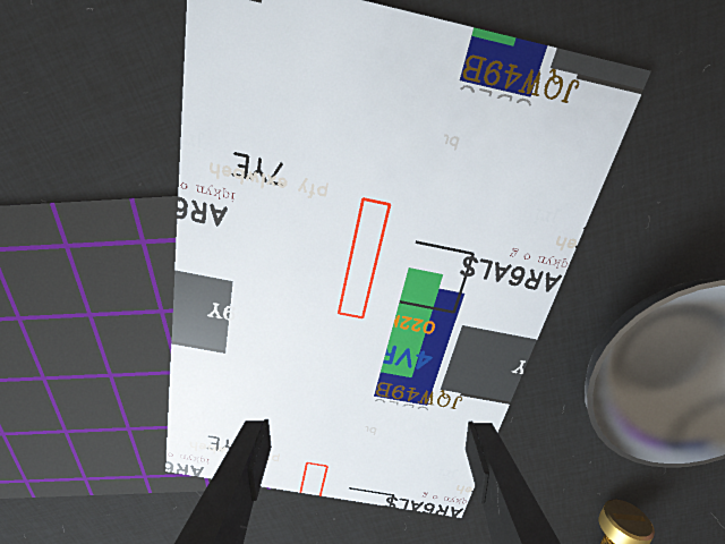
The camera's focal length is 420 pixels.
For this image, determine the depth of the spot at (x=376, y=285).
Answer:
The camera sees the spot at (x=376, y=285) at a depth of 235 mm.
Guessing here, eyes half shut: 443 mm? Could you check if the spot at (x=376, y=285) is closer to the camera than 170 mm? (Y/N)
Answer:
N
